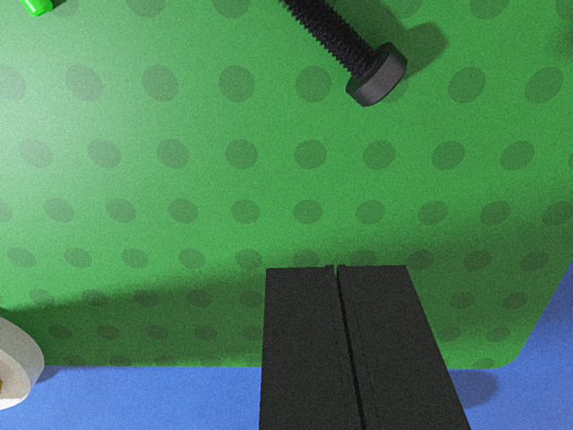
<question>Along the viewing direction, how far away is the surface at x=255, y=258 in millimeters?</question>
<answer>206</answer>
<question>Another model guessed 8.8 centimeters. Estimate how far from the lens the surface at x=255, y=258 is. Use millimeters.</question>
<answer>206</answer>
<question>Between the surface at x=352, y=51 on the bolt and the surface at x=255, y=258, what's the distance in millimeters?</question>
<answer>117</answer>
